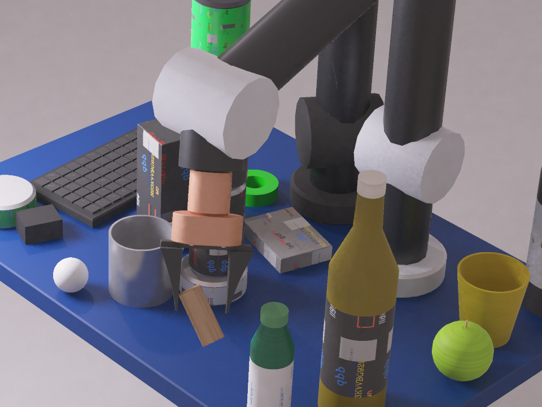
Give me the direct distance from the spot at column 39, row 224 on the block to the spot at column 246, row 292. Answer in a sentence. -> Going straight from the spot at column 39, row 224 on the block to the spot at column 246, row 292 covers 28 centimeters.
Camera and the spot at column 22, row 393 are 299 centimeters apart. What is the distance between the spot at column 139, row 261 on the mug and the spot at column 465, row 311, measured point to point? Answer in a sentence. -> The direct distance between the spot at column 139, row 261 on the mug and the spot at column 465, row 311 works out to 41 centimeters.
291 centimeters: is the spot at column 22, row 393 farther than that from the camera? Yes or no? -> yes
